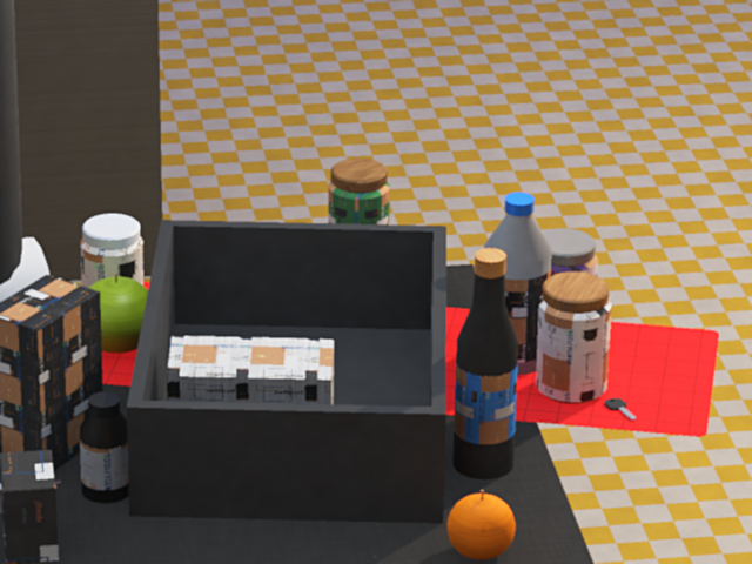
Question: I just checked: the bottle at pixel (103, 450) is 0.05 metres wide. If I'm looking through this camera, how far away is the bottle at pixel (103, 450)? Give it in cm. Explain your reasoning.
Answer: True size ≈ 5.0 cm (from the question)
Endpoints: (80, 448), (127, 447)
Size in pixels = √((127 − 80)² + (448 − 447)²) = 47 px
Focal length ≈ 3130 px
Distance from the camera = focal length × true size ÷ size in pixels = 3130 × 5.0 ÷ 47 = 333.0 cm
